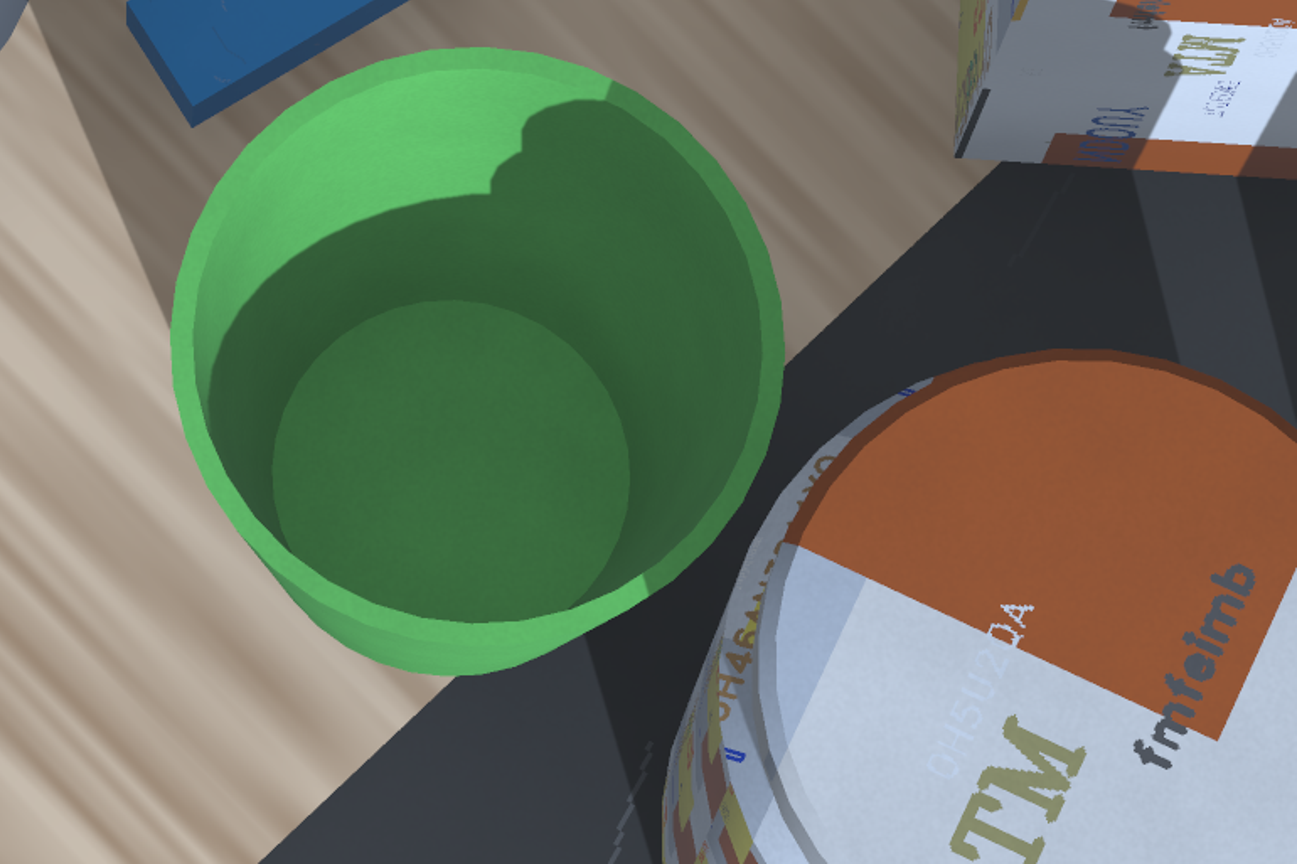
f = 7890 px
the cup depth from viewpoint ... 1.12 m.
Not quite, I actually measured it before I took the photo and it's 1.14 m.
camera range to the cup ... 1.14 m.
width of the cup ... 0.08 m.
